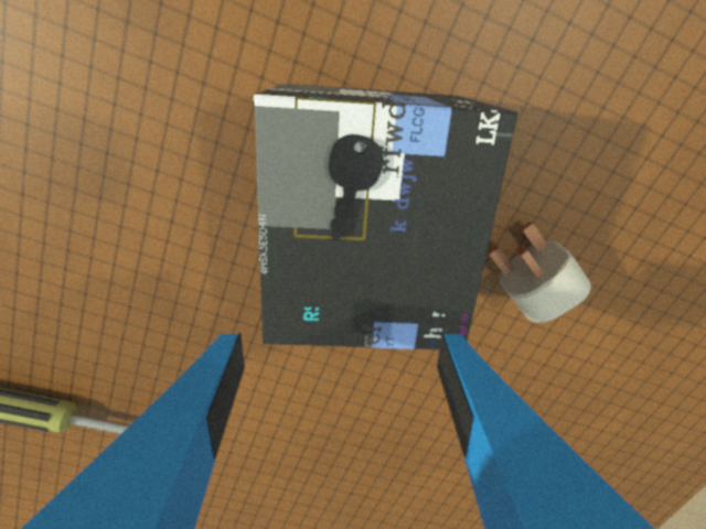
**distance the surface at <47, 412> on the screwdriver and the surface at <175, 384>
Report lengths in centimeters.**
approximately 22.9 cm

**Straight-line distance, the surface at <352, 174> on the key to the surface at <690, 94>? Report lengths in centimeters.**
approximately 19.5 cm

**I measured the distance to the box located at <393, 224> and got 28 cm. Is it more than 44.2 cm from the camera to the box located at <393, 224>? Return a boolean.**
false

